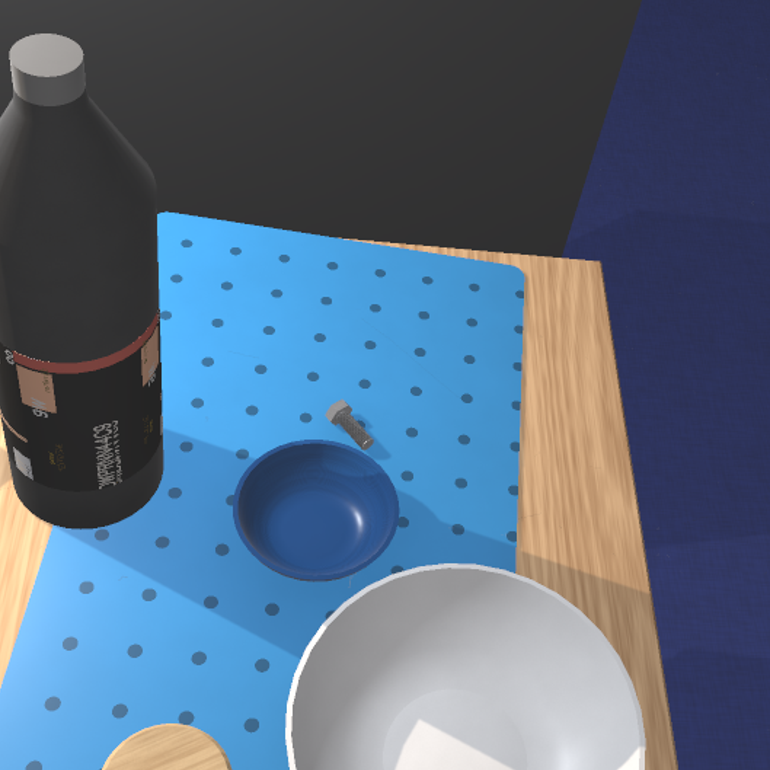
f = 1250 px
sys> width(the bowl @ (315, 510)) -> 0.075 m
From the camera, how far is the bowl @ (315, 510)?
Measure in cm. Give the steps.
True size = 7.5 cm, as given
Edges: (233, 510), (398, 510)
Size in pixels = 398 - 233 = 165 px
Distance from the camera = focal length · true size / size in pixels = 1250 · 7.5 / 165 = 56.8 cm
